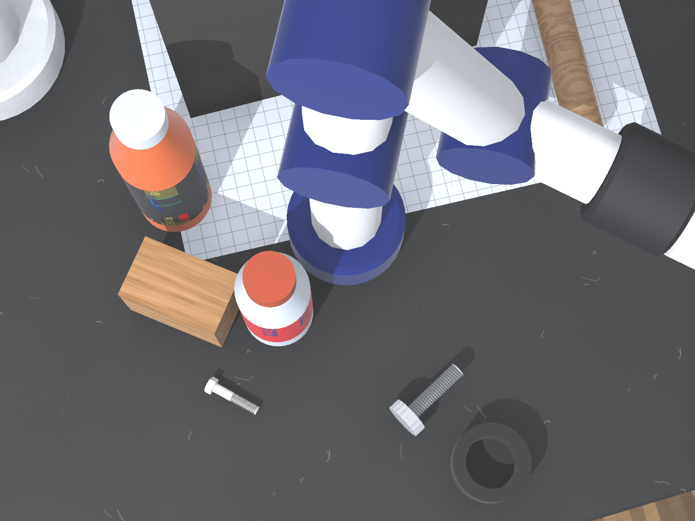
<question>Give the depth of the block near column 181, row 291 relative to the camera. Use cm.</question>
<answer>72.7</answer>
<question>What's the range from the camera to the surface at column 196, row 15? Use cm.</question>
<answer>66.5</answer>
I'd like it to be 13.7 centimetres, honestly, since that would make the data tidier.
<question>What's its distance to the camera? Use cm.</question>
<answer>66.5</answer>
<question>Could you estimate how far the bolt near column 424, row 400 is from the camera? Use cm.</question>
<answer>74.2</answer>
